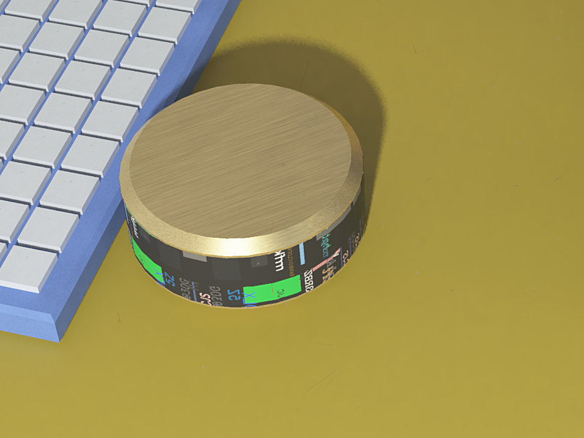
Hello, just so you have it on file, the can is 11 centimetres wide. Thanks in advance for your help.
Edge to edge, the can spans 11 centimetres.
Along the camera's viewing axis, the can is 78 centimetres out.
